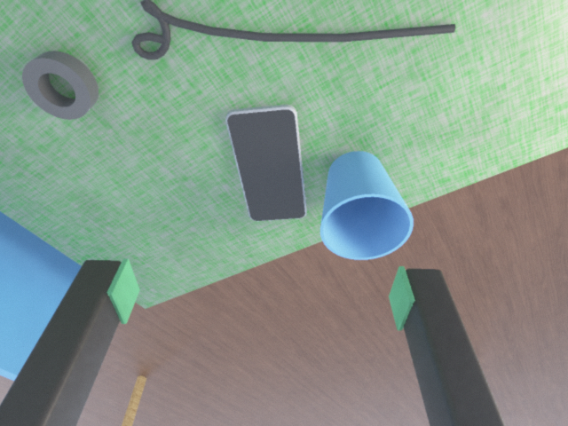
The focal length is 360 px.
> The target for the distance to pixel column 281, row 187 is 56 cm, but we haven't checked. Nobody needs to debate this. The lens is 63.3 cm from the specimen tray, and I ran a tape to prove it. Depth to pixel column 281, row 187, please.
Approximately 41.5 cm
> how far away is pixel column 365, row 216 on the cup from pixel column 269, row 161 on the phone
Approximately 12.2 cm
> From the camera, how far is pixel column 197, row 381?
Approximately 247.4 cm
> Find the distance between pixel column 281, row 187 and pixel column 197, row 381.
Approximately 244.1 cm
